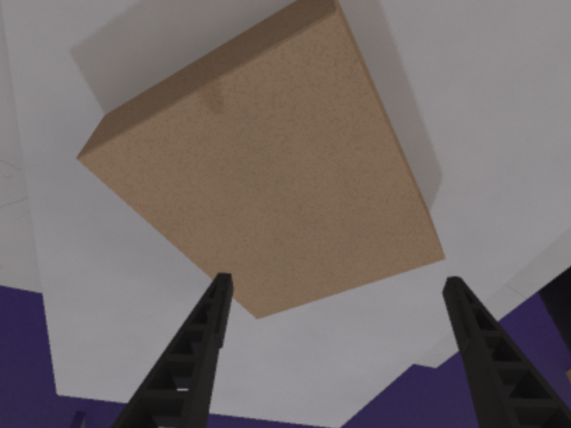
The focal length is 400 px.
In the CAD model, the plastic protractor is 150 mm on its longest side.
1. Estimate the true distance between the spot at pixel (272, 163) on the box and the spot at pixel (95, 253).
160 mm
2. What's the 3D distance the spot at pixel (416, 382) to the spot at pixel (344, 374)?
2427 mm
